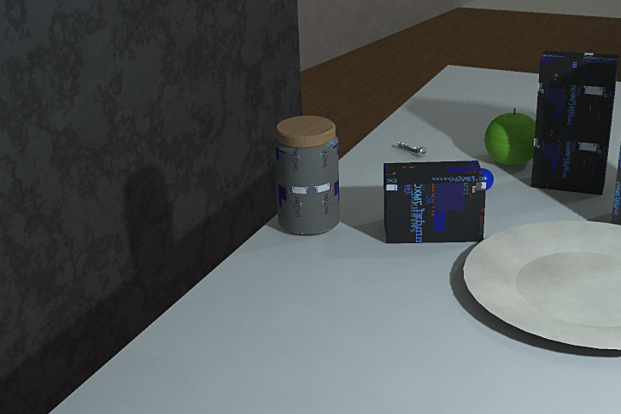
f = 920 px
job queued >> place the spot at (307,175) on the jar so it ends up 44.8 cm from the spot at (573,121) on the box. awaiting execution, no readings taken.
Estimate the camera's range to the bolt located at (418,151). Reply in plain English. Measured from the camera, the bolt located at (418,151) is 132.6 cm away.
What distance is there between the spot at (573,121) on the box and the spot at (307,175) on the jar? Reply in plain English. The spot at (573,121) on the box and the spot at (307,175) on the jar are 35.1 cm apart.
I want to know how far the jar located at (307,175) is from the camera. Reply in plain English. The jar located at (307,175) sits 108.6 cm from the camera.
